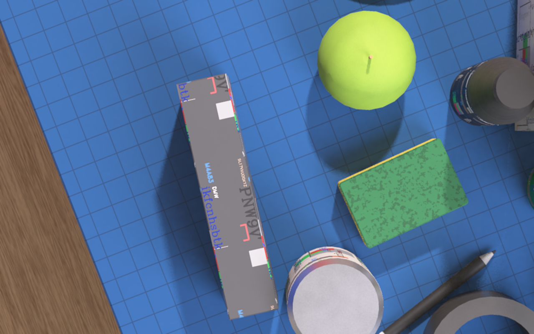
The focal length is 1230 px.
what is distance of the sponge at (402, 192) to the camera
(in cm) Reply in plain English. The distance between the lens and the sponge at (402, 192) is 101.6 centimetres.
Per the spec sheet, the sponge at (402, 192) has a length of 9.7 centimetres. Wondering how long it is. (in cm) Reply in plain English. The span of the sponge at (402, 192) along its longest direction is 9.7 centimetres.
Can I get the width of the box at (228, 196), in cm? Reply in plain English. For the box at (228, 196), the width is 4.3 centimetres.
